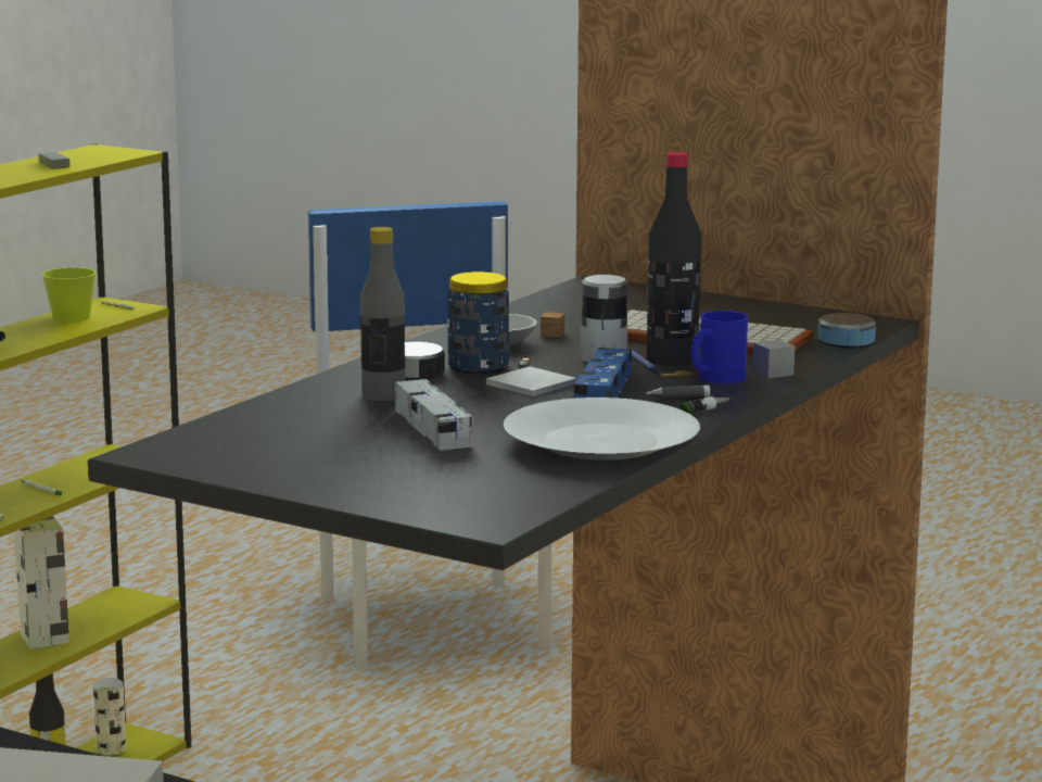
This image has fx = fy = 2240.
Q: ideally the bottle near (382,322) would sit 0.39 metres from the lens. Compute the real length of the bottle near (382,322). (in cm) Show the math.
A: Depth ~ 300.8 cm
Edge pixels: (381, 227), (383, 400)
Size in the image = sqrt((383 - 381)**2 + (400 - 227)**2) = 173 px
Real size = depth * size in the image / focal length = 300.8 * 173 / 2240 = 23.2 cm
